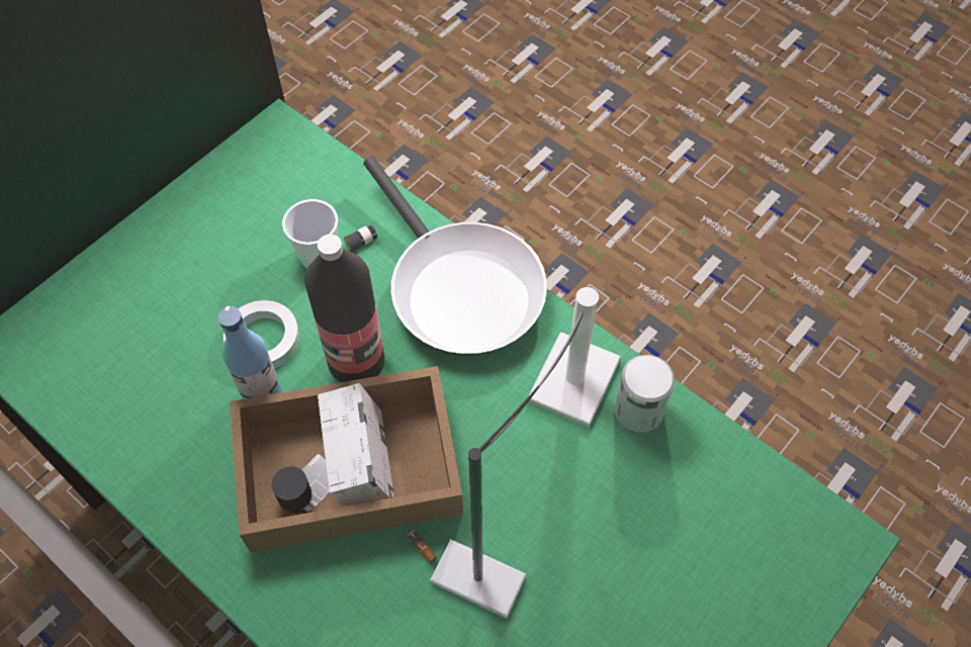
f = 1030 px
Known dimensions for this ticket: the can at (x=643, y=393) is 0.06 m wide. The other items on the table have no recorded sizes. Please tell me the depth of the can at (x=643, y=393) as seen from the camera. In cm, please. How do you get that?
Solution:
True span = 6.0 cm (as stated)
Endpoints: (619, 385), (668, 401)
Apparent span = sqrt((668 - 619)^2 + (401 - 385)^2) = 52 px
Depth = focal length * true span / apparent span = 1030 * 6.0 / 52 = 118.8 cm
